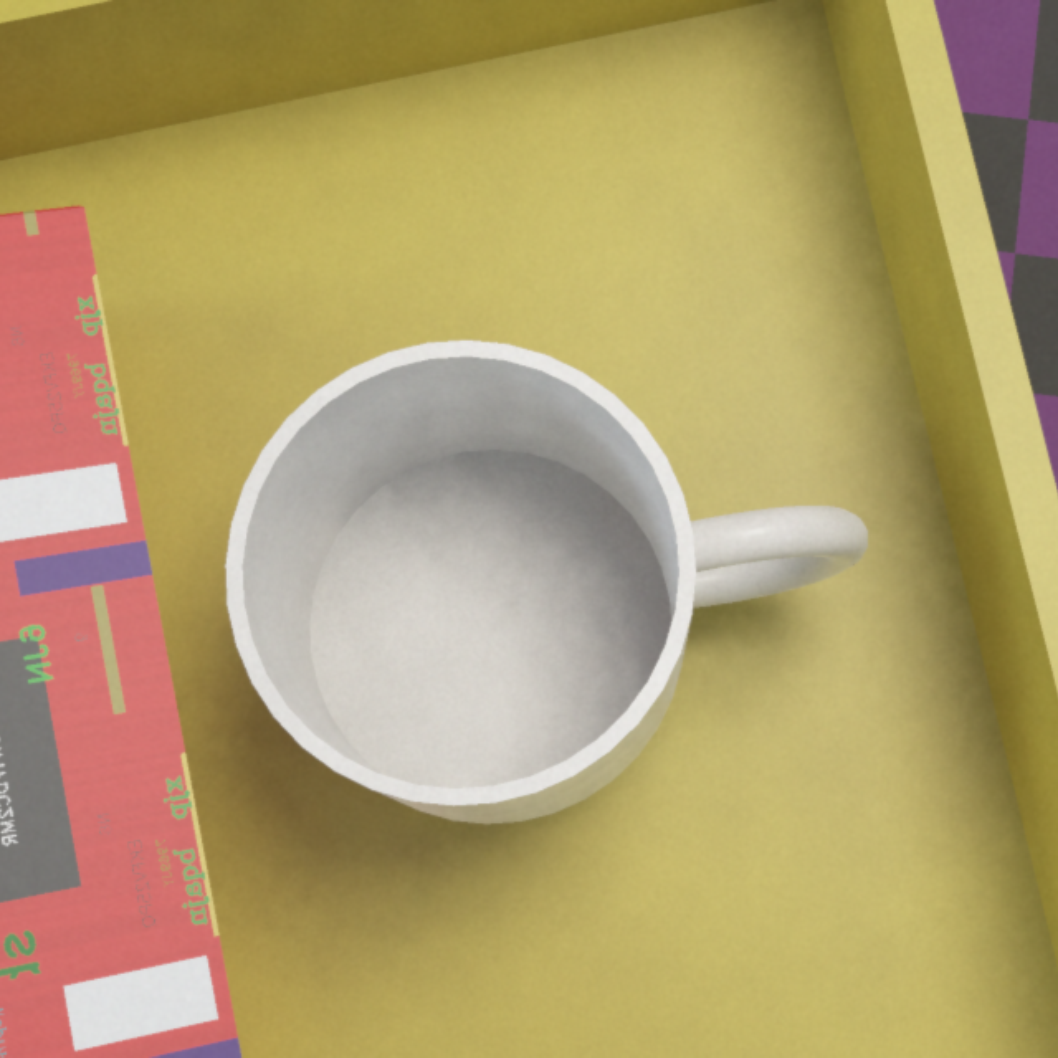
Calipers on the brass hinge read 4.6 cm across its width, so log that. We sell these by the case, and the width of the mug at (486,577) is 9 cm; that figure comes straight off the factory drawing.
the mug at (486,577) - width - 9 cm.
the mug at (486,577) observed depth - 52 cm.
